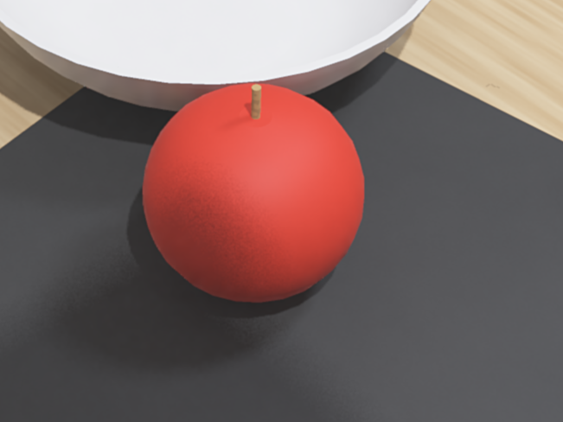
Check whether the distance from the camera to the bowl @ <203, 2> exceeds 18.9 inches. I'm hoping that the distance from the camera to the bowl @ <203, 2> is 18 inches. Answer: Yes
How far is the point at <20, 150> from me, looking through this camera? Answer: 20.4 inches
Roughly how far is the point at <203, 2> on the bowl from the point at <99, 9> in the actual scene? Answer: 1.4 inches
